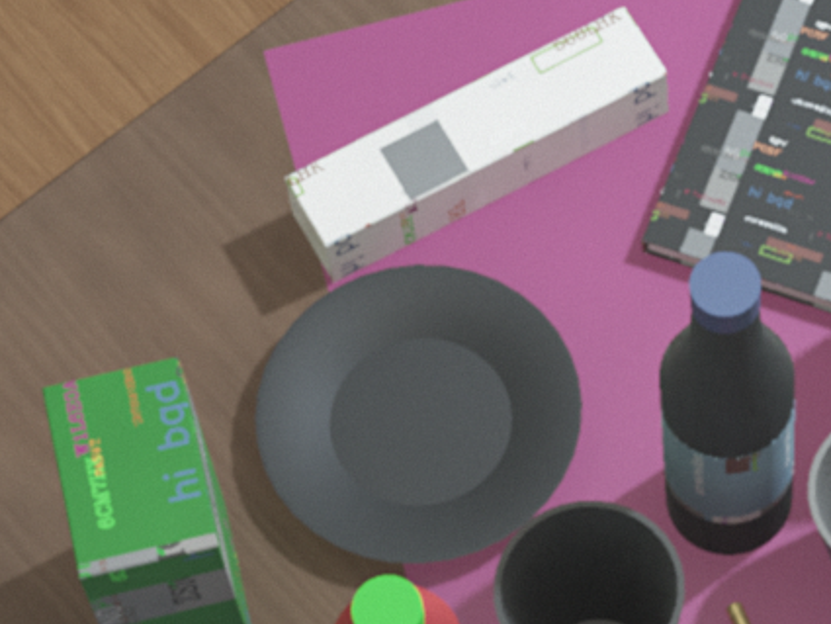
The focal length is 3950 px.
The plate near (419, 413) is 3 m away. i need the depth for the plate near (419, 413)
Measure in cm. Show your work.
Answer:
Depth: about 300.0 cm (your figure)
Answer: 300.0 cm
